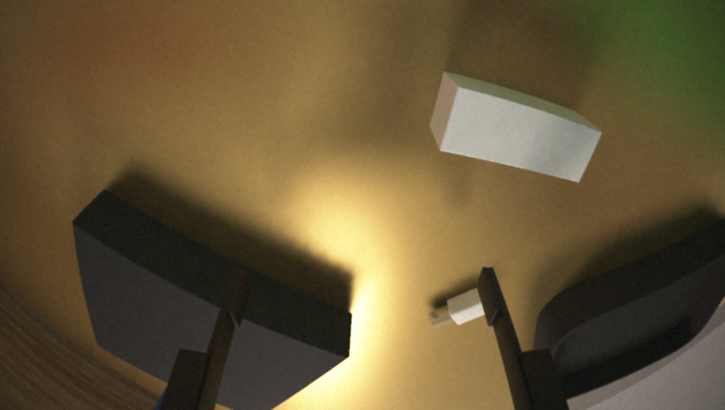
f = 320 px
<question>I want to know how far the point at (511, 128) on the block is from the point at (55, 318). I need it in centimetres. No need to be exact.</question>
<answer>~54 cm</answer>
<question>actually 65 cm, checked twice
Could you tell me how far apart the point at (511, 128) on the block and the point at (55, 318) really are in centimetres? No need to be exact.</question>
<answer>I'll go with the given 65 cm.</answer>
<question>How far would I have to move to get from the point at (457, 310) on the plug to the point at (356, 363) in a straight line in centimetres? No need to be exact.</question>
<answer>It comes to 14 cm.</answer>
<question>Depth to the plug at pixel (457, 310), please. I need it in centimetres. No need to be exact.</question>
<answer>The depth is 22 cm.</answer>
